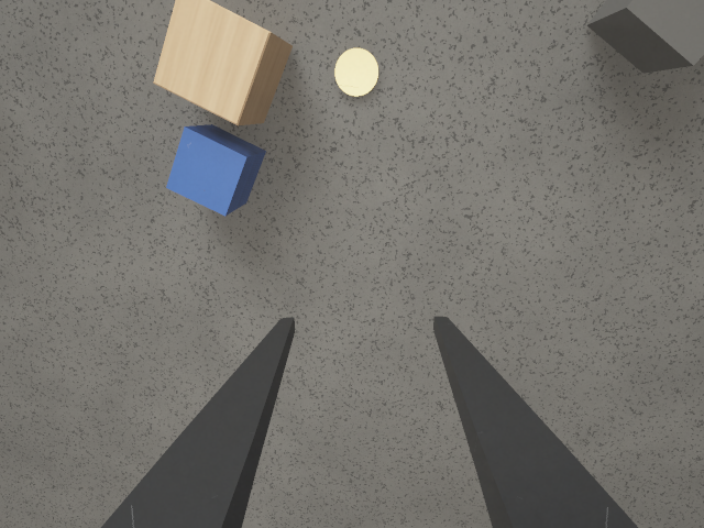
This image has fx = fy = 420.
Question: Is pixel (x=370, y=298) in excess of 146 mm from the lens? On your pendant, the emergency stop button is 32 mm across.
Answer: yes

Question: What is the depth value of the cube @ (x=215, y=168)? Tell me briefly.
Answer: About 170 mm from the camera.

